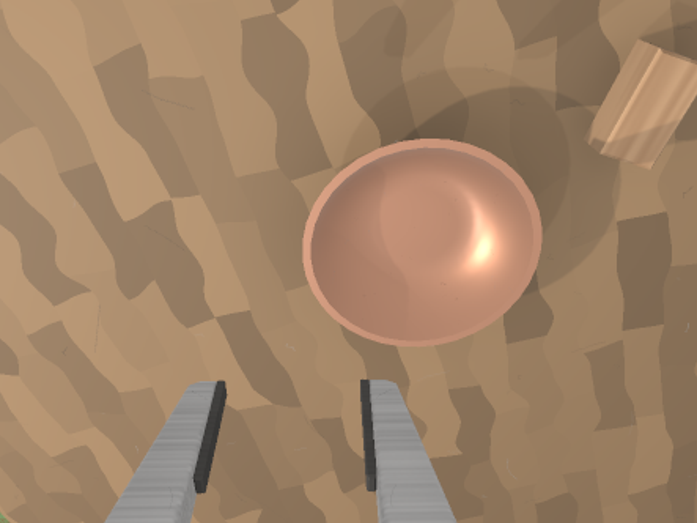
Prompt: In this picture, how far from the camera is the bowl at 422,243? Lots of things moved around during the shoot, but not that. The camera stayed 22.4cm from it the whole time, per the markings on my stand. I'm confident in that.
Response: 22.4cm

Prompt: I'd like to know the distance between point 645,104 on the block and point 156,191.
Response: 17.3cm

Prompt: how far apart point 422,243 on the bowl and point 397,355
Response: 6.1cm

